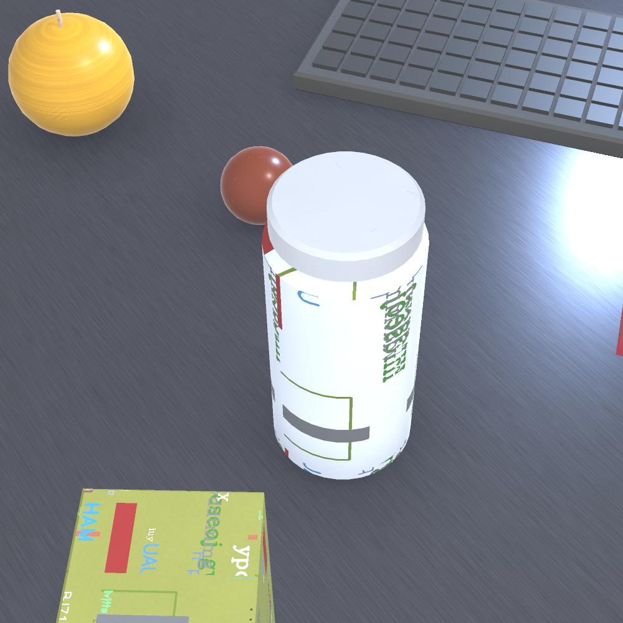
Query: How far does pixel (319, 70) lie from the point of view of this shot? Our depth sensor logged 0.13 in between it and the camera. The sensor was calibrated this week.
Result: 0.13 in can't be right. It looks like about 26.3 in.
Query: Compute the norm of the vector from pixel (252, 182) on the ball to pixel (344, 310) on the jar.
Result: I'd say 7.5 in.
